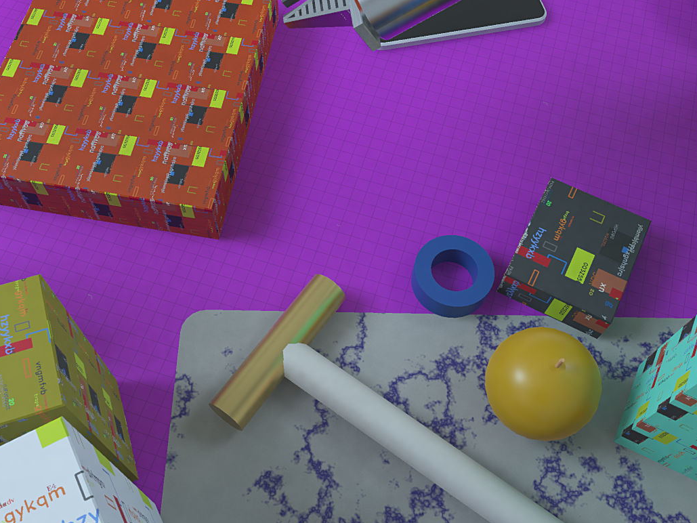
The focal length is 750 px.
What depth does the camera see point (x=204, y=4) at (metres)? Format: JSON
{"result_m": 0.584}
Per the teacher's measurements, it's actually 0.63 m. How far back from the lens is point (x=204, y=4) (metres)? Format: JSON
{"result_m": 0.63}
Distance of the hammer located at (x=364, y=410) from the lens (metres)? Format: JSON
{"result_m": 0.494}
